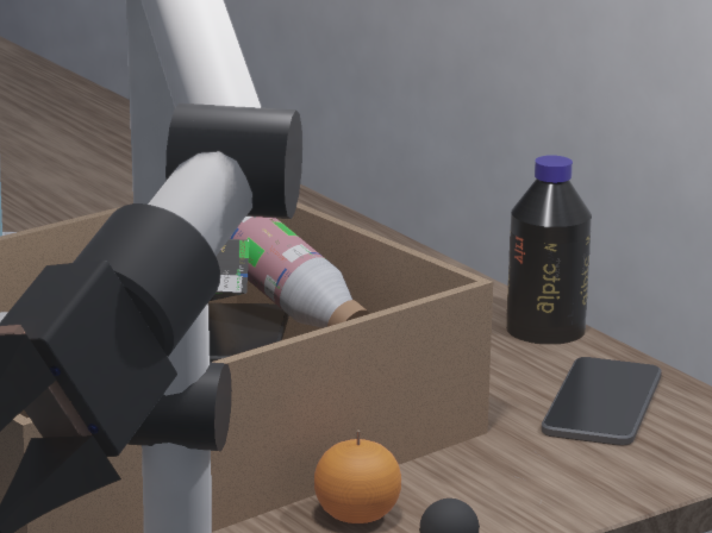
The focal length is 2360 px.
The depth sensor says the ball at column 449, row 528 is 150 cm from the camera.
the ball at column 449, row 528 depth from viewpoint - 150 cm
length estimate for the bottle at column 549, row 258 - 15 cm
